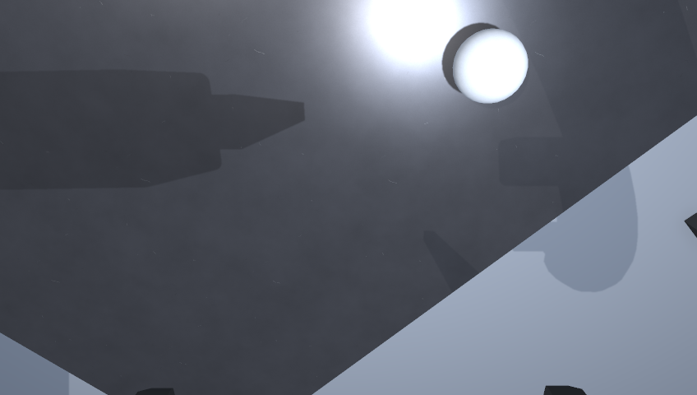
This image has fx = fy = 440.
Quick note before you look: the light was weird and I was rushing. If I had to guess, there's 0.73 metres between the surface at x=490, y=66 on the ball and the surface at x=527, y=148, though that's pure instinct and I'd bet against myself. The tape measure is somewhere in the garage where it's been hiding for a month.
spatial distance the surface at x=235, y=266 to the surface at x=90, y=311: 0.178 metres
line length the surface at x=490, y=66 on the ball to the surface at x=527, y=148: 0.117 metres
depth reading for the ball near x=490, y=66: 0.324 metres
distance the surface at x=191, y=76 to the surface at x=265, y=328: 0.284 metres
